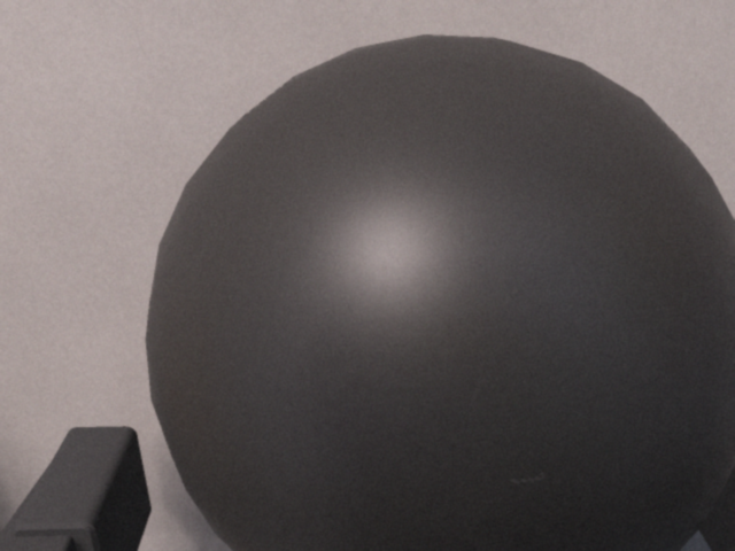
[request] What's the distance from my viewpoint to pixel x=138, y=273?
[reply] 3.7 inches
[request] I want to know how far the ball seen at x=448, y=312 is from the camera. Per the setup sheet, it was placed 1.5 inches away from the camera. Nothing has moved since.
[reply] 1.5 inches
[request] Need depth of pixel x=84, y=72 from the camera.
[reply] 3.2 inches
